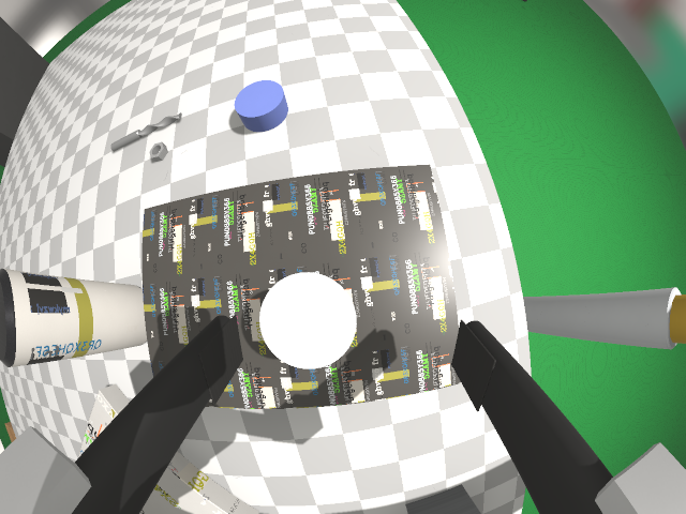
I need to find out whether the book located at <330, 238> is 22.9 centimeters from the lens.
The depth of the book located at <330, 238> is 16.4 centimeters.
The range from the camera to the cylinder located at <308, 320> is 11.1 centimeters.
